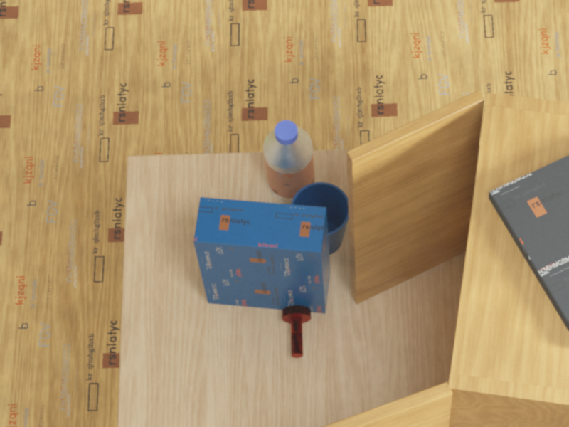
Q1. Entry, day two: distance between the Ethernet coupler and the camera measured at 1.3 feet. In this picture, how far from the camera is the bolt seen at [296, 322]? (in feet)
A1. roughly 7.2 feet

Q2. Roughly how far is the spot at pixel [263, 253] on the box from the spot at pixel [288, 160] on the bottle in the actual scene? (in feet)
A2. roughly 0.6 feet

